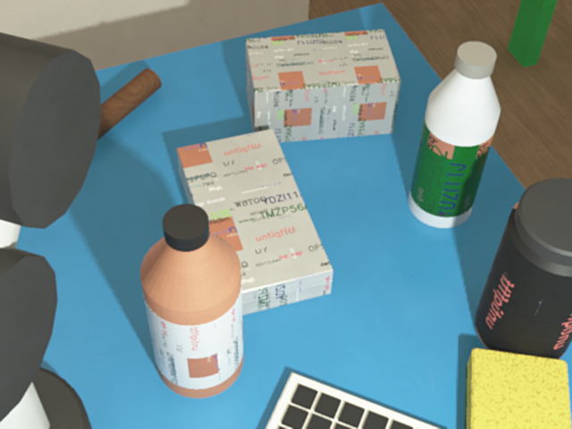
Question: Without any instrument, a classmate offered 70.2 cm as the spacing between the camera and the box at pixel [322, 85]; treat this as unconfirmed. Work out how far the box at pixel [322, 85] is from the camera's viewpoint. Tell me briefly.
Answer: It's roughly 79.8 cm from the lens.

